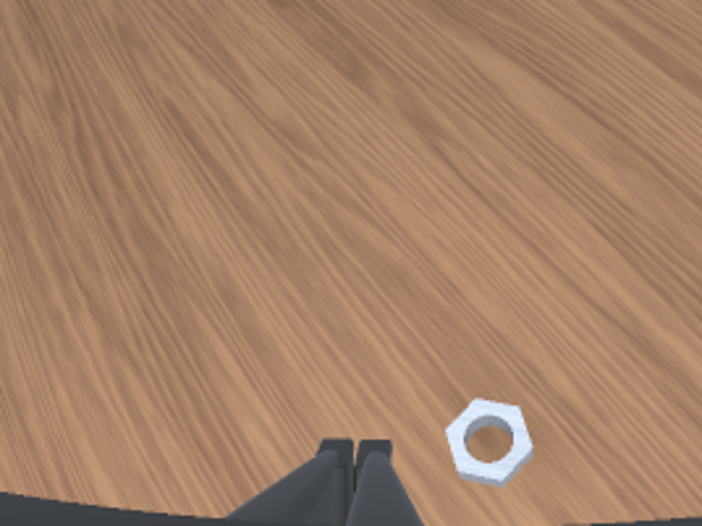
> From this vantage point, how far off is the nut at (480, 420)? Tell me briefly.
Around 17.8cm.
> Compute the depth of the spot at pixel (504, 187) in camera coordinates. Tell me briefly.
About 21.8cm.
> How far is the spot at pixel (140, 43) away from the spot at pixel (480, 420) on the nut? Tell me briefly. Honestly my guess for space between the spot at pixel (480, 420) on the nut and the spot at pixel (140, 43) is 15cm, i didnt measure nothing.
roughly 21.3cm
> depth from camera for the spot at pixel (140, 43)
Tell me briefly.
The spot at pixel (140, 43) sits about 29.1cm away.
